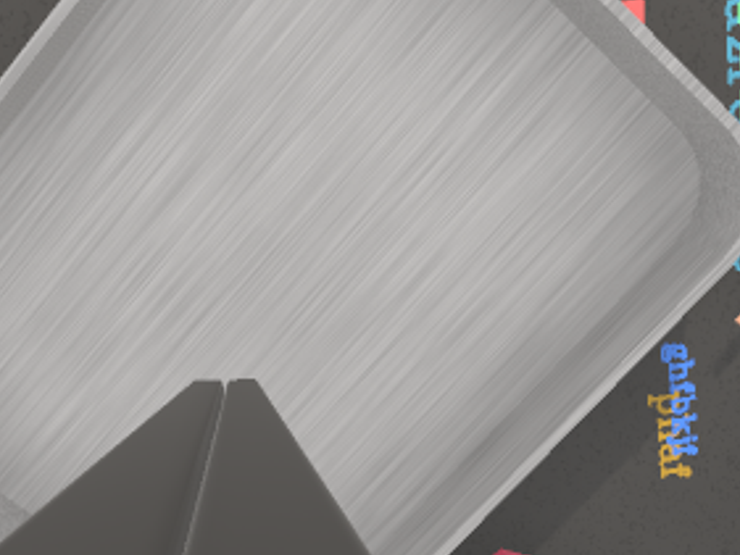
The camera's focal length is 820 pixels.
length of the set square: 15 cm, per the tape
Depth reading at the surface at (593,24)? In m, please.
0.244m
